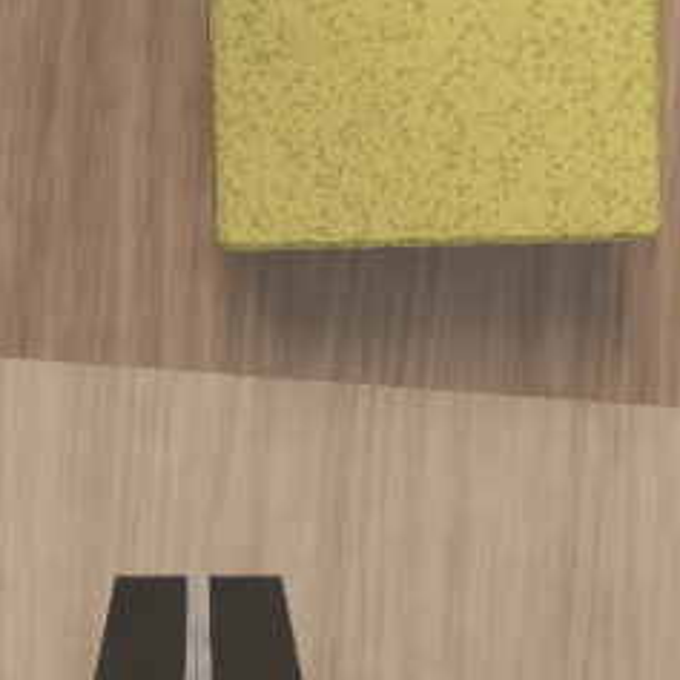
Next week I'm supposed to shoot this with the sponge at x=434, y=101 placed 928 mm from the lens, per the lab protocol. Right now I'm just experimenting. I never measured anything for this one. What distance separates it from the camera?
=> It's 240 mm away.
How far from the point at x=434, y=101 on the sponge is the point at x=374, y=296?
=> ~61 mm
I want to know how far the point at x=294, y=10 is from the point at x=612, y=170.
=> Around 86 mm, point to point.
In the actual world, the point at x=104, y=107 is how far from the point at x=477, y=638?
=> Looks like 178 mm.
